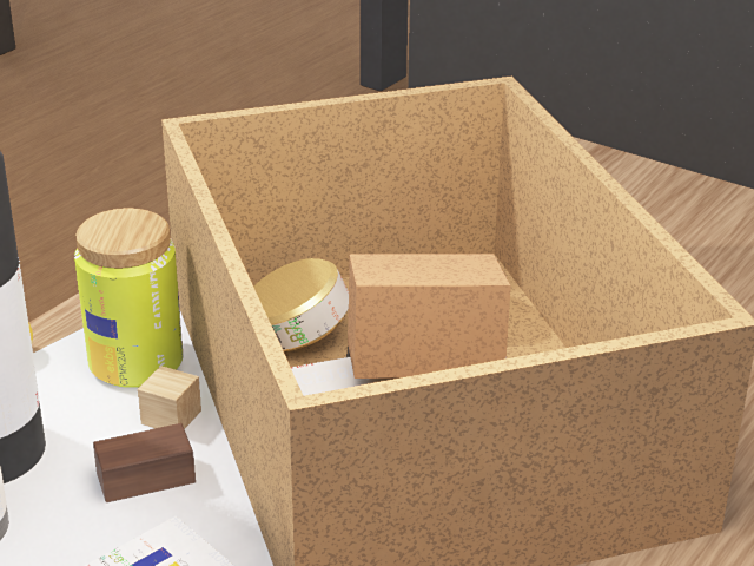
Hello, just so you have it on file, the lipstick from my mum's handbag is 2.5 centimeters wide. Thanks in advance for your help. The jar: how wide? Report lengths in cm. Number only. 7
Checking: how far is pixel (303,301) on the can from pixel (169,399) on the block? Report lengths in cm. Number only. 14
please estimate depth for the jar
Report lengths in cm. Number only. 103
